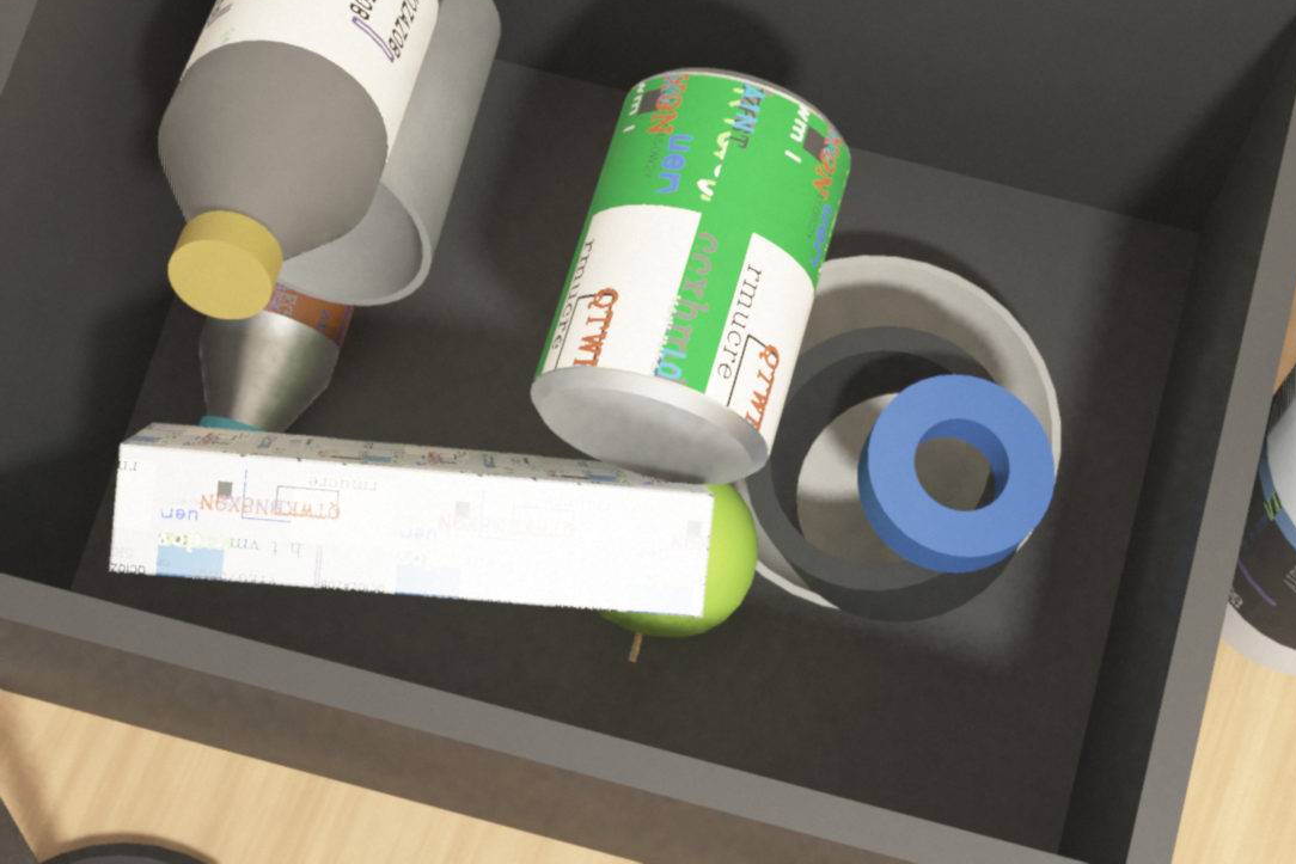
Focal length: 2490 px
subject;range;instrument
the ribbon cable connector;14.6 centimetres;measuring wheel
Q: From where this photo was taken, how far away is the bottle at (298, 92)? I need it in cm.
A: 73.2 centimetres
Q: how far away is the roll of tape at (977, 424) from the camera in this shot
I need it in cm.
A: 82.1 centimetres
